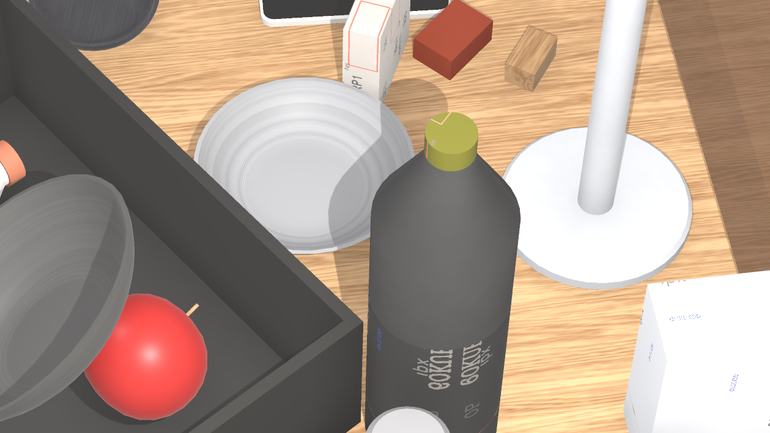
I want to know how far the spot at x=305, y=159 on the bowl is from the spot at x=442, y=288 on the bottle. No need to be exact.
0.3 m
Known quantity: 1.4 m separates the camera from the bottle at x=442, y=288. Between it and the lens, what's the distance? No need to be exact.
1.4 m
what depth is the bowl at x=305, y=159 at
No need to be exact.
1.7 m
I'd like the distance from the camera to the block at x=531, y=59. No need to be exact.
1.8 m
